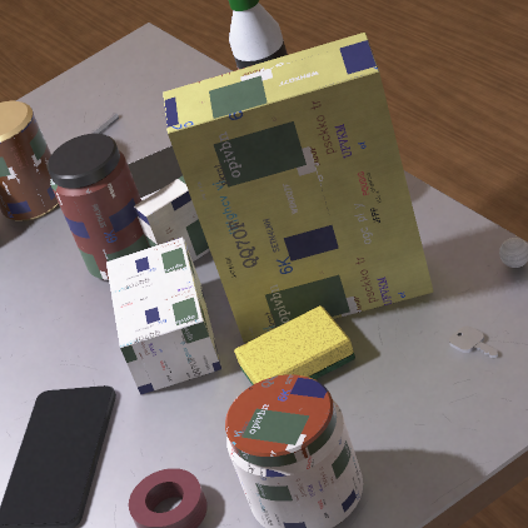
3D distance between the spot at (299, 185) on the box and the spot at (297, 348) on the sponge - 14.1 cm
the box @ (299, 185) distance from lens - 118.1 cm
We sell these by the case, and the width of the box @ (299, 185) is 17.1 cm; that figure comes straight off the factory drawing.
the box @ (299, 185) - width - 17.1 cm
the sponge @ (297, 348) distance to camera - 121.8 cm
